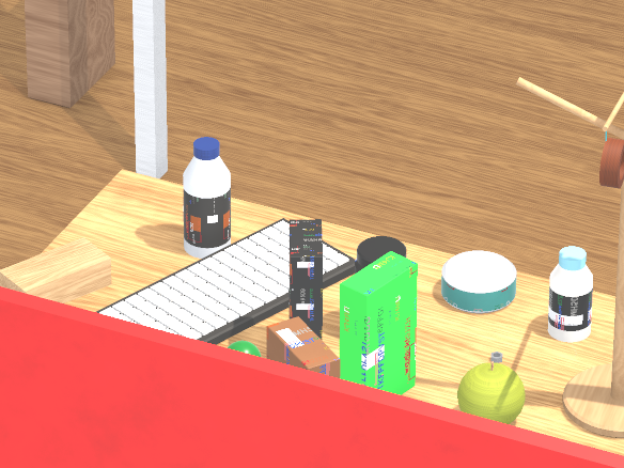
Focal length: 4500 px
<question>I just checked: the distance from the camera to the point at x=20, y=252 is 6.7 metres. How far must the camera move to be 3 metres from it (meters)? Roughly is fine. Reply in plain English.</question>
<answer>That comes to 3.7 metres.</answer>
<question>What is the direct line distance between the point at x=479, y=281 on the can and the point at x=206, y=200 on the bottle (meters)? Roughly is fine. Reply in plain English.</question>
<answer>Straight-line distance, the point at x=479, y=281 on the can to the point at x=206, y=200 on the bottle: 0.3 metres.</answer>
